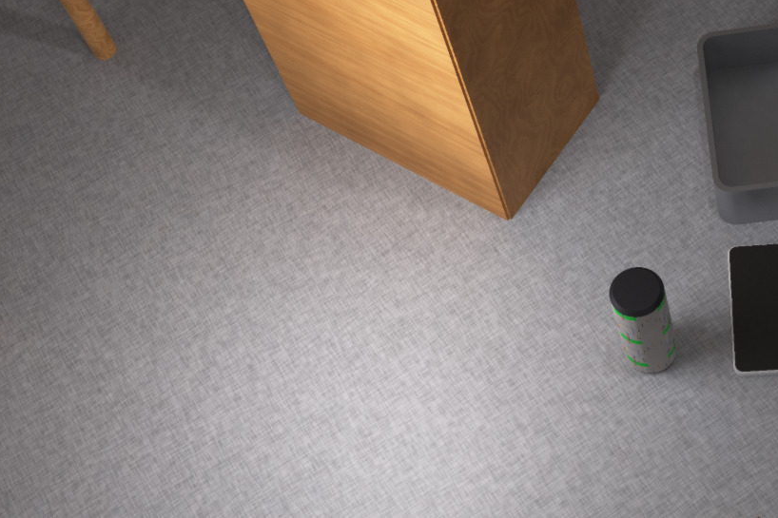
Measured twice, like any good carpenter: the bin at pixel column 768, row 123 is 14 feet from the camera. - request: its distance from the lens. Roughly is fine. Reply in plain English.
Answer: Depth: 14 feet.
